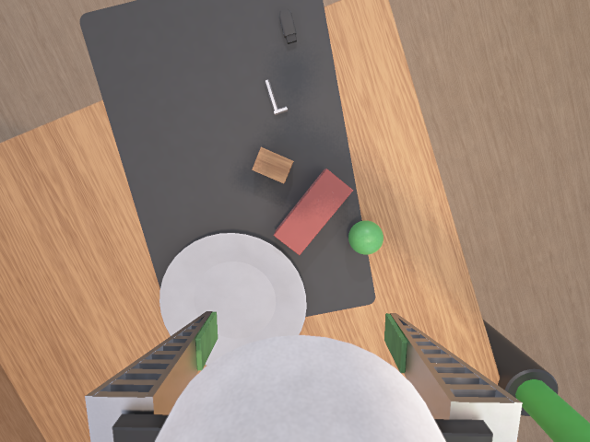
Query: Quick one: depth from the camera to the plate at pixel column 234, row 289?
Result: about 49.8 cm
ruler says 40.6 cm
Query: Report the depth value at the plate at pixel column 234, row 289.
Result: 40.6 cm
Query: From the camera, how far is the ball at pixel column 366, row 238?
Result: about 35.3 cm
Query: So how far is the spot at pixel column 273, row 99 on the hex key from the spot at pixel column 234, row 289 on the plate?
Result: about 24.8 cm
